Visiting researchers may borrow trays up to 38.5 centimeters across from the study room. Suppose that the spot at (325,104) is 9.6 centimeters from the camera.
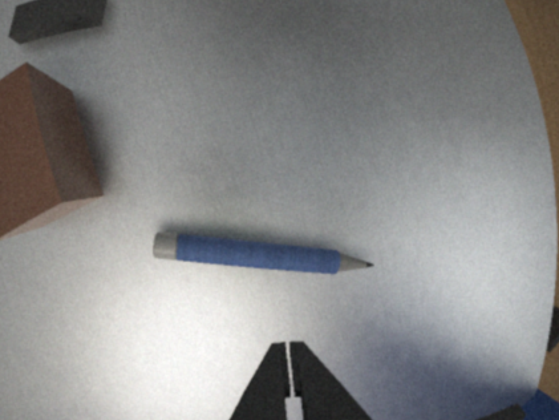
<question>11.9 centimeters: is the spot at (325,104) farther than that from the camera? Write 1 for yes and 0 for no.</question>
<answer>0</answer>
